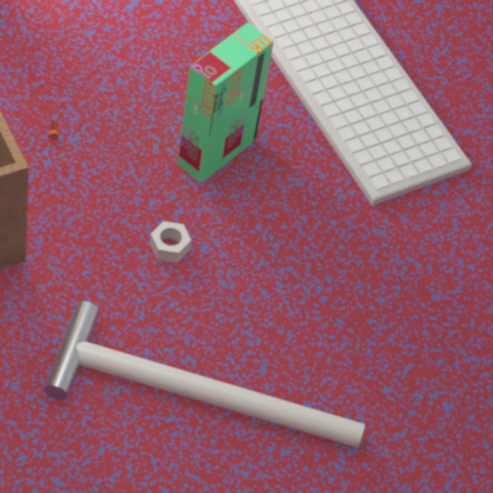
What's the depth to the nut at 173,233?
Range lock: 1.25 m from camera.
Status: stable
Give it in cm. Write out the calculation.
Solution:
Depth ≈ 125.0 cm (given)
So the depth is 125.0 cm.
